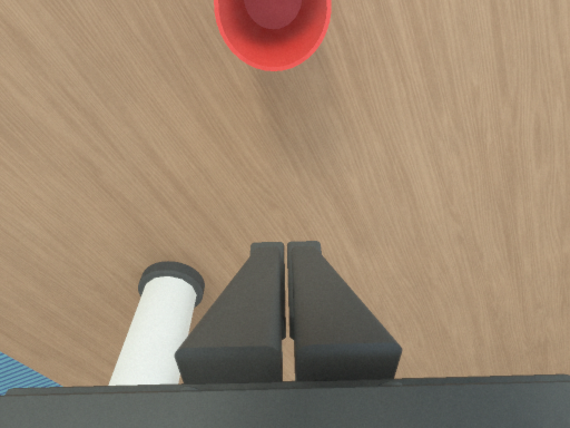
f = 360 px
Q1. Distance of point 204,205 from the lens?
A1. Approx. 0.437 meters.

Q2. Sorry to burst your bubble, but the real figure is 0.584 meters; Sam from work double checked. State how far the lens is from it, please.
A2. 0.584 meters.

